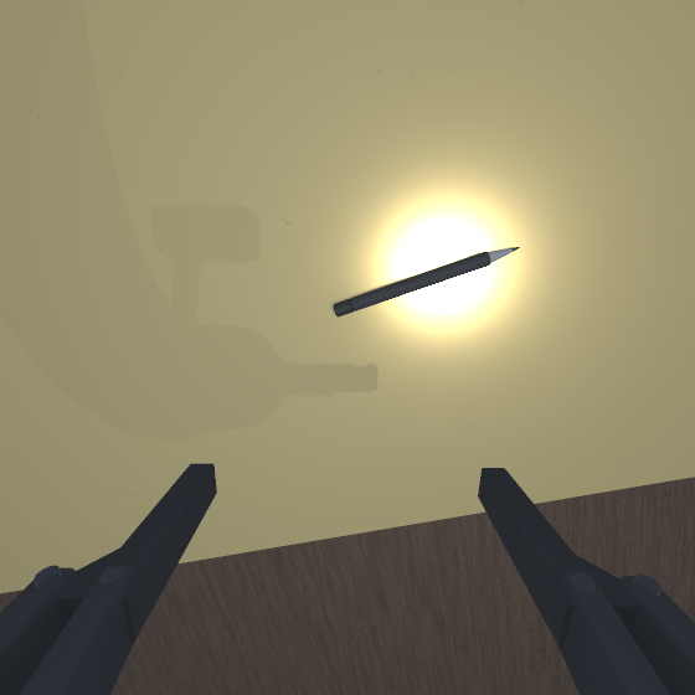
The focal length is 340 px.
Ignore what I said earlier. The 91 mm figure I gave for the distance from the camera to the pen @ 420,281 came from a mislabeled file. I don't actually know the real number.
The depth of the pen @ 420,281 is 221 mm.
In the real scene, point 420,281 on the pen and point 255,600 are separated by 1621 mm, point to point.
